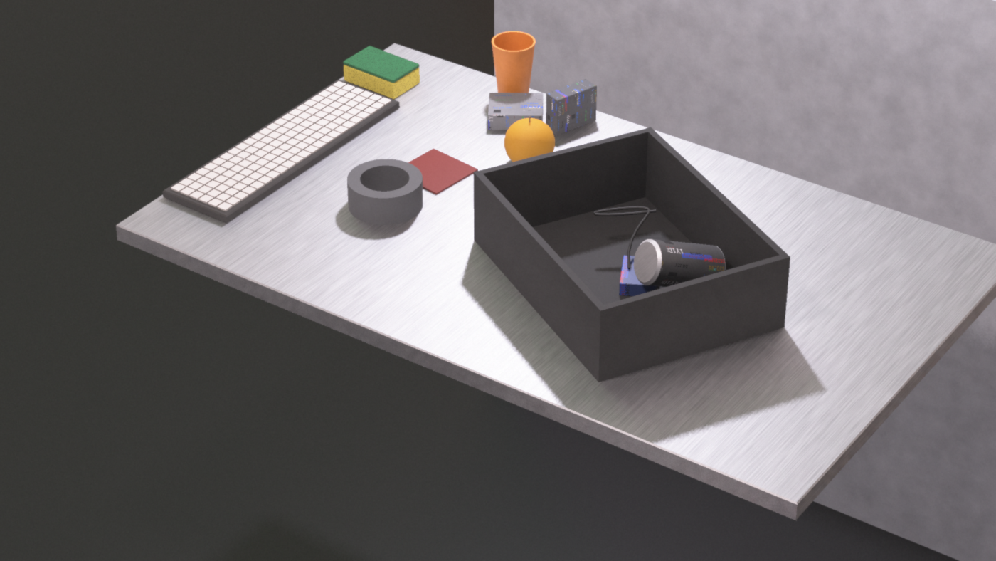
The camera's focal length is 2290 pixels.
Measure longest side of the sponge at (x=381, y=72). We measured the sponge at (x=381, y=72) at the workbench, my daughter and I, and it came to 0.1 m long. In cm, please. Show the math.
Actual size ≈ 10.0 cm, as given
Answer: 10.0 cm
